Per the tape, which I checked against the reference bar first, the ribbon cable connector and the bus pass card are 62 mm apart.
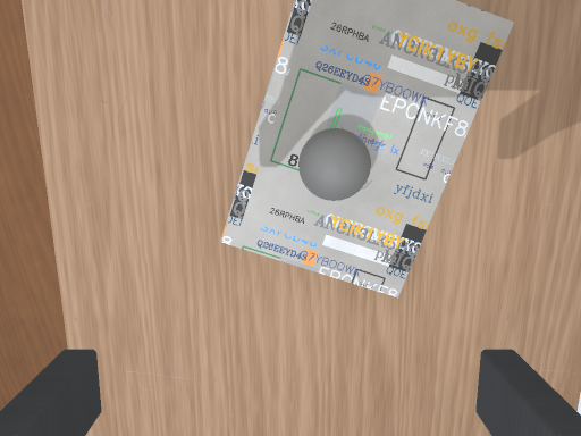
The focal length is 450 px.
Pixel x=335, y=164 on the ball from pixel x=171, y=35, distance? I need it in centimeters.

13.6

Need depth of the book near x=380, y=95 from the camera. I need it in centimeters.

27.9

